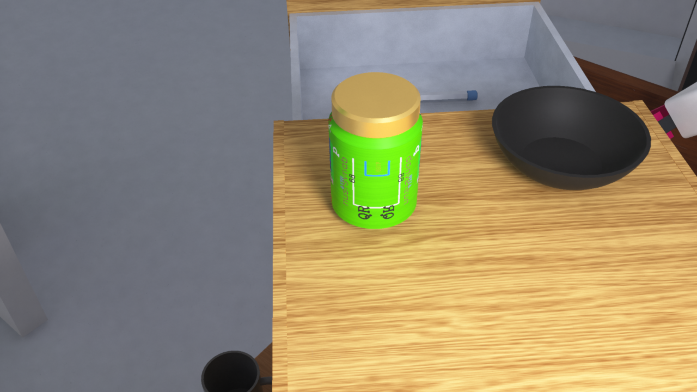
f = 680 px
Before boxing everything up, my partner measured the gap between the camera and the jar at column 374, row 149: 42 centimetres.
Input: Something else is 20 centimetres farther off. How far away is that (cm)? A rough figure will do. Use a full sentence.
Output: Going by the figure you gave, it's 62 centimetres.
